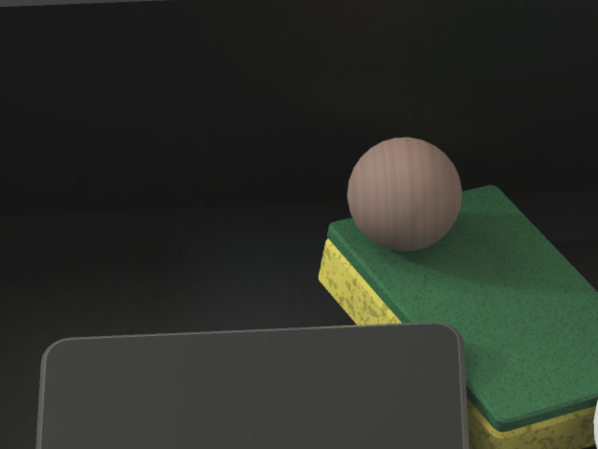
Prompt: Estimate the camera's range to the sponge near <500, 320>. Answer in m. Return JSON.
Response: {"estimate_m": 0.99}

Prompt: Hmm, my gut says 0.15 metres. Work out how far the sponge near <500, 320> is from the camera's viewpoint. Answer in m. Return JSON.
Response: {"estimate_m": 0.99}

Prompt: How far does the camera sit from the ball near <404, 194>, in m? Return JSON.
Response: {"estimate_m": 0.98}

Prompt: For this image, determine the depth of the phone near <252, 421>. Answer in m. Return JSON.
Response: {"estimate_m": 0.95}

